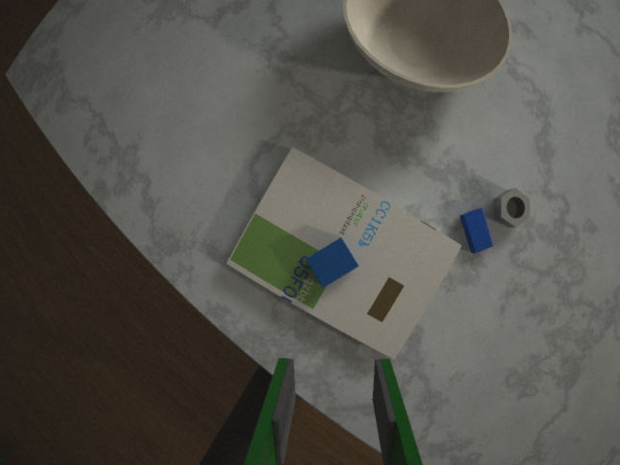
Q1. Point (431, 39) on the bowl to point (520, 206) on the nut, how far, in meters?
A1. 0.19 meters

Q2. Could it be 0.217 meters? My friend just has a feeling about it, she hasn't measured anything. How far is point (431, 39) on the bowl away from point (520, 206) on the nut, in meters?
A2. 0.19 meters

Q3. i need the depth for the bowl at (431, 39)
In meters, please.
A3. 0.3 meters

